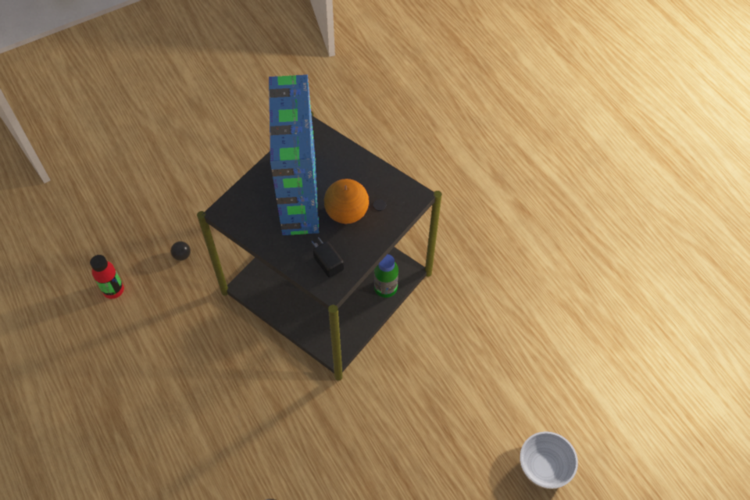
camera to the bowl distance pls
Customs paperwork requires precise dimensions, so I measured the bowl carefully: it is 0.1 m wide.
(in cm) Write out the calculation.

Actual span ≈ 10.0 cm (your figure)
Edges: (527, 439), (569, 480)
Apparent span = √((569 - 527)² + (480 - 439)²) = 59 px
Focal length ≈ 840 px
Depth = focal length × actual span / apparent span = 840 × 10.0 / 59 = 142.4 cm
